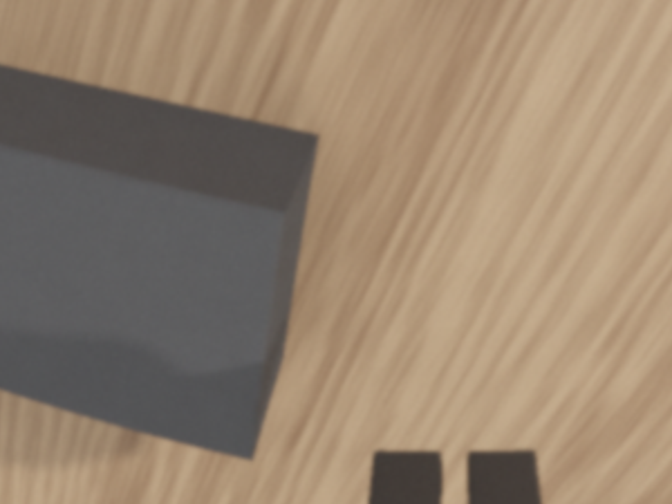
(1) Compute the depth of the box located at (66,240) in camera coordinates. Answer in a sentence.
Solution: It's roughly 14.6 centimeters from the lens.
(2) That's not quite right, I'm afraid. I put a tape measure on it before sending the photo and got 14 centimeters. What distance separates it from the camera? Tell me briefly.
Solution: Based on your figure, 14 centimeters.
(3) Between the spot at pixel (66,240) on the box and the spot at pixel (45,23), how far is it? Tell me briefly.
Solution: Straight line: 5.2 centimeters.
